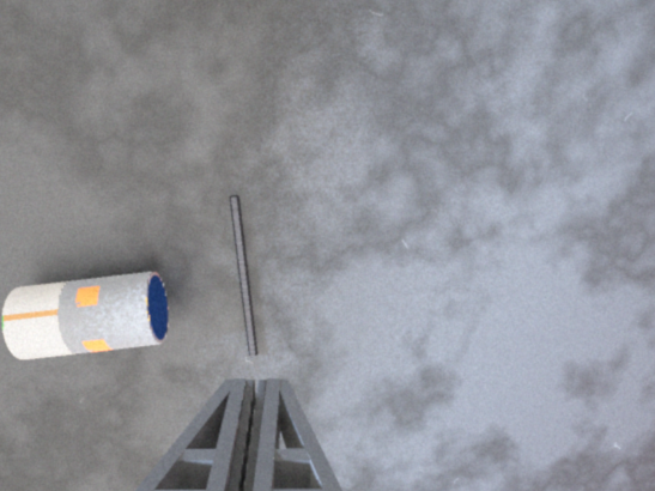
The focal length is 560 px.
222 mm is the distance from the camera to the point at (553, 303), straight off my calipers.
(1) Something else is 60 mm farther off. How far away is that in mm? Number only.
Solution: 282
